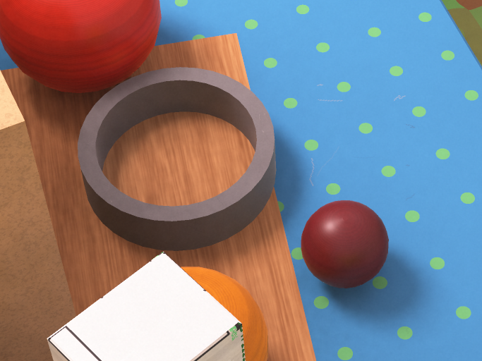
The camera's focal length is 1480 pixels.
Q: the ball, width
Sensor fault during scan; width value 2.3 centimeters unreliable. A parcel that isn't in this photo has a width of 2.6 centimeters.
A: ~3.9 centimeters
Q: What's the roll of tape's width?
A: ~9.1 centimeters
